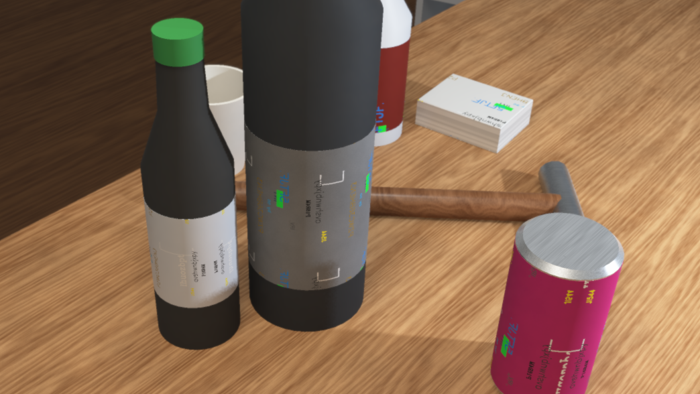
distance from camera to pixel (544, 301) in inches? 21.4 inches
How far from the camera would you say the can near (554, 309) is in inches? 21.4 inches
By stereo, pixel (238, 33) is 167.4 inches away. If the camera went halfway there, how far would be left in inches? 83.7 inches
